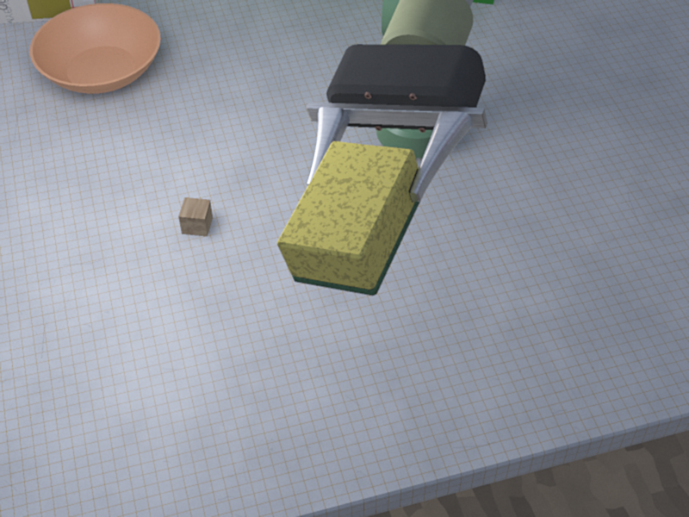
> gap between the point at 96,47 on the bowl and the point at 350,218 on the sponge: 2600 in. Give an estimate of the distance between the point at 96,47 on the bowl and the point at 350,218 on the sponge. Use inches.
That 2600 in doesn't fit this picture. I'd estimate 24.4 in.
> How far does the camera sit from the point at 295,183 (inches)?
41.7 in
